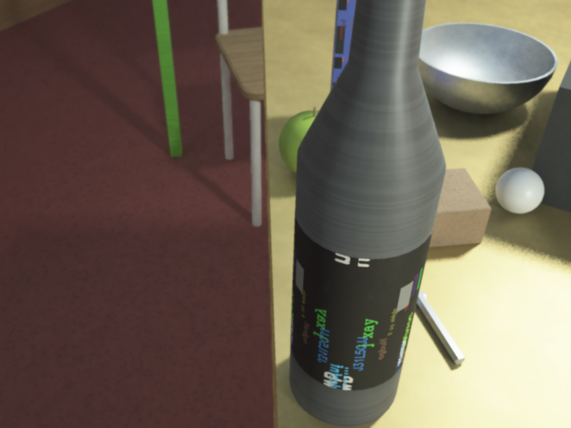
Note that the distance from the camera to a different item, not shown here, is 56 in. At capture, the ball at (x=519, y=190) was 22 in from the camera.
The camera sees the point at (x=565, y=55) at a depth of 34.2 in.
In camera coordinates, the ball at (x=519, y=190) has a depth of 22 in.
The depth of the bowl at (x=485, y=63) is 31.3 in.
